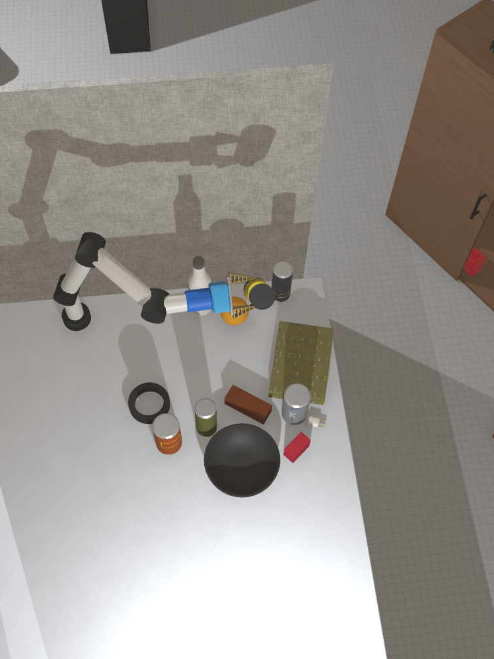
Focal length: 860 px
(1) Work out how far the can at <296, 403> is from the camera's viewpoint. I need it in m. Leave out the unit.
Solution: 2.09
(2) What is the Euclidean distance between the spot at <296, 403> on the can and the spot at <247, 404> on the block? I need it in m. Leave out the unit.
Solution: 0.15
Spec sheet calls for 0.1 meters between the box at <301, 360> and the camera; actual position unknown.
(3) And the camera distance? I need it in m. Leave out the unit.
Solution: 2.23
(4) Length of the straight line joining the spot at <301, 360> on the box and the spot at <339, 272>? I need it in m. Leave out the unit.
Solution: 0.97
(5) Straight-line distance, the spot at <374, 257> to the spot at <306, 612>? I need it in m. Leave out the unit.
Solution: 1.54
